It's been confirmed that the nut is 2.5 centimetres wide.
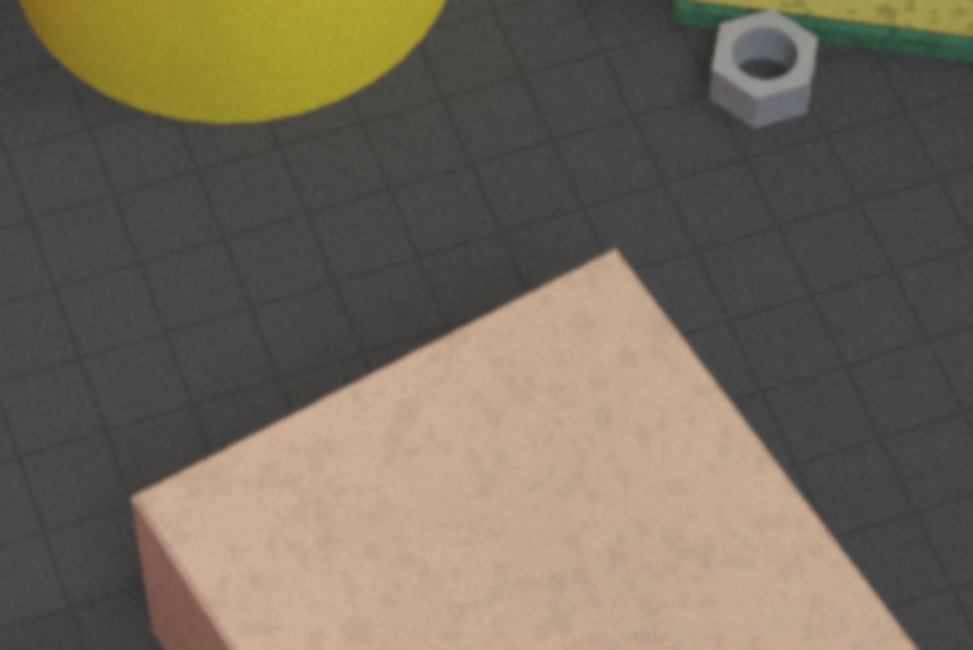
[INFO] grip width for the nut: 2.5 centimetres
